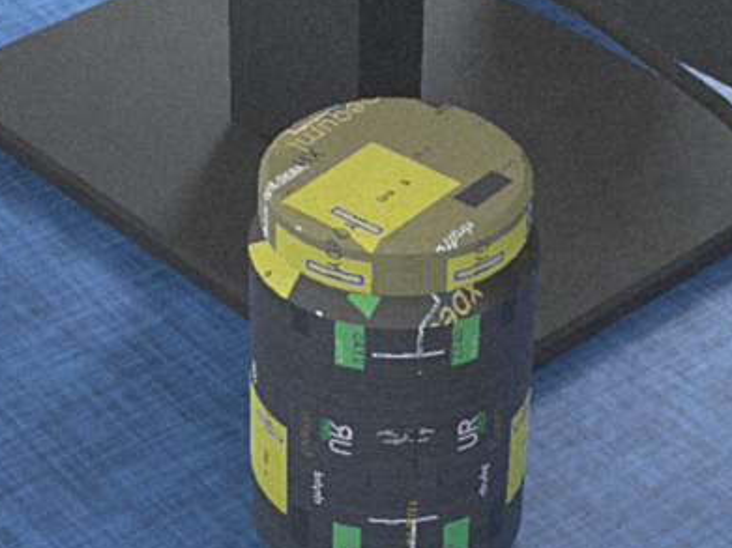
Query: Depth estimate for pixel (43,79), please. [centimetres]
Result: It's roughly 77.2 centimeters from the lens.
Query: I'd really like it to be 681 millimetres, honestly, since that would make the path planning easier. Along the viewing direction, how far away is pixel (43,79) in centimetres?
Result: Maybe 77.2 centimeters.
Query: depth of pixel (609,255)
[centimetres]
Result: Around 70.3 centimeters.
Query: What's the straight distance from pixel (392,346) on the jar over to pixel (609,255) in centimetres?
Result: Estimated: 16.4 centimeters.
